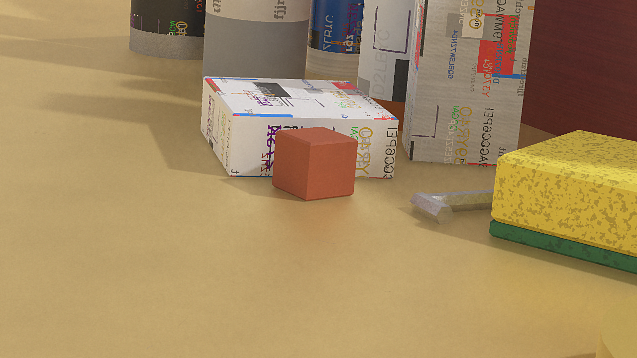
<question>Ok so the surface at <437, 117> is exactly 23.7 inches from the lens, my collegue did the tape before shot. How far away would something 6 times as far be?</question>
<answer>142.2 inches</answer>
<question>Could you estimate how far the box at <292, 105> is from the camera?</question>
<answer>22.7 inches</answer>
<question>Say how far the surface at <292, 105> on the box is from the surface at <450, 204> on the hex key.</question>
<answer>3.7 inches</answer>
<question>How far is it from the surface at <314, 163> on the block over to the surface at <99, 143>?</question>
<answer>4.8 inches</answer>
